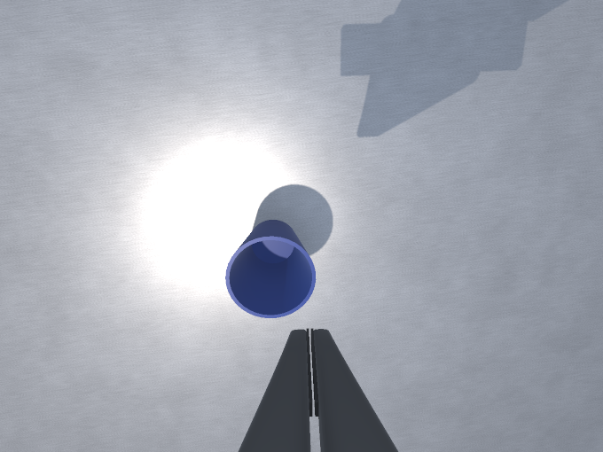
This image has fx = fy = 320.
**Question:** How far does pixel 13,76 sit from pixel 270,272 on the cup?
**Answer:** ~27.6 cm

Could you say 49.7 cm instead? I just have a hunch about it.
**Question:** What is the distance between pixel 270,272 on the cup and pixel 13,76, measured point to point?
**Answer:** ~27.6 cm

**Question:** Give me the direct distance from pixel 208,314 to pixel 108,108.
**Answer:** ~22.1 cm

